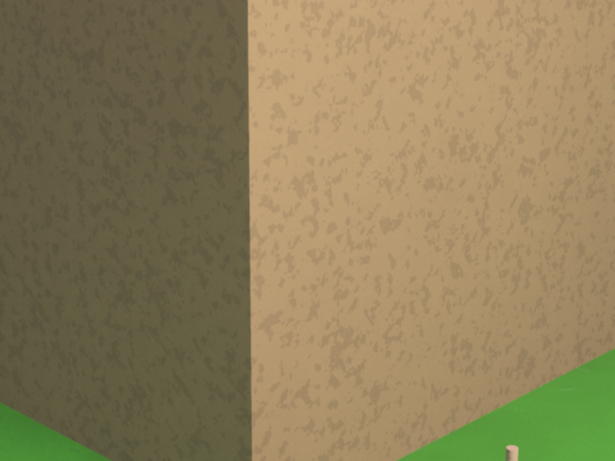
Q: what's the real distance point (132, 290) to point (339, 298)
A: Approximately 6.2cm
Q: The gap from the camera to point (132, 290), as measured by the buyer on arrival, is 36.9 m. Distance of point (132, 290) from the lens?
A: I think there's been a mix-up: it looks like 36.9cm, not 36.9 m.
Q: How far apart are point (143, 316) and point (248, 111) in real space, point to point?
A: Approximately 8.2cm
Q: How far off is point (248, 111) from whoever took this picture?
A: Approximately 31.8cm
